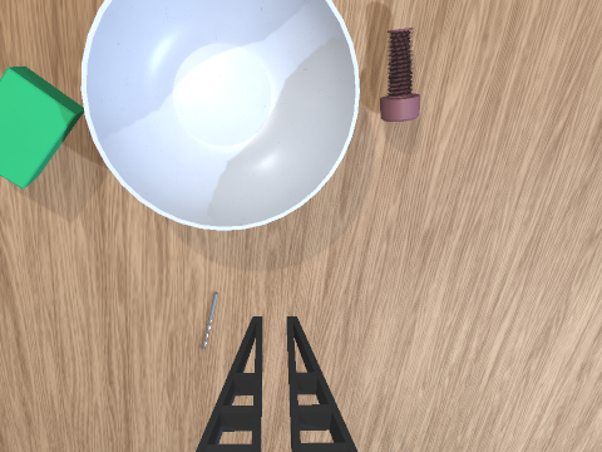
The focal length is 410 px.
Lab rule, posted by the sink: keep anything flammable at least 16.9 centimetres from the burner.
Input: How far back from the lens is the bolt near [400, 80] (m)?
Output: 0.321 meters
